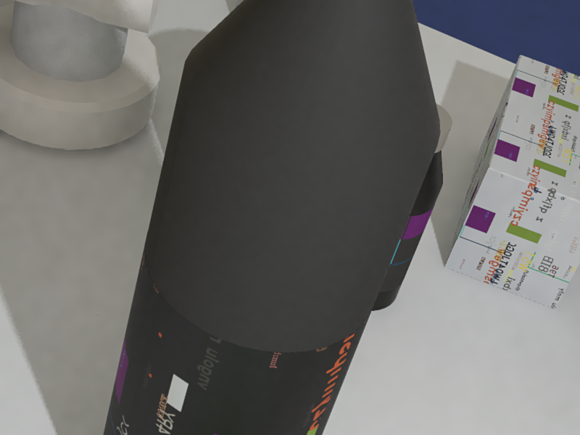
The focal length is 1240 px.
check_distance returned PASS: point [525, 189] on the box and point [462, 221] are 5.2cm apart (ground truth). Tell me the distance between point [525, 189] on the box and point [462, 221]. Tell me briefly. That's given as 5.2cm.
